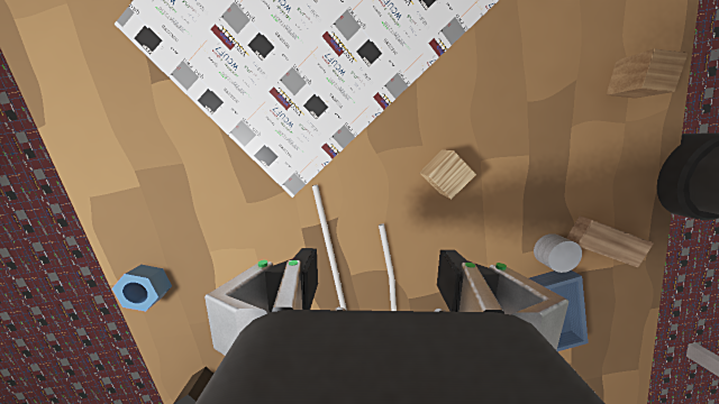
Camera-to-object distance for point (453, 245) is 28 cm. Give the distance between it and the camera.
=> 28 cm
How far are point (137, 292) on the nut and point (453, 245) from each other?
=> 35.2 cm
